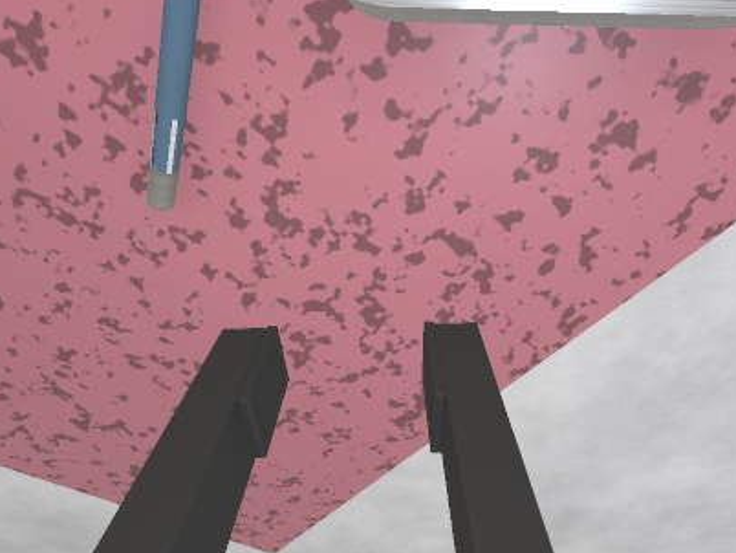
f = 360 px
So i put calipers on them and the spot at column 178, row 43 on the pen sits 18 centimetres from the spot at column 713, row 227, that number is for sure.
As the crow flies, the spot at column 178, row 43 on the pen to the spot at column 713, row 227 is 18 centimetres.
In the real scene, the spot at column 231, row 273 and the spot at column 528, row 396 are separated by 15 centimetres, point to point.
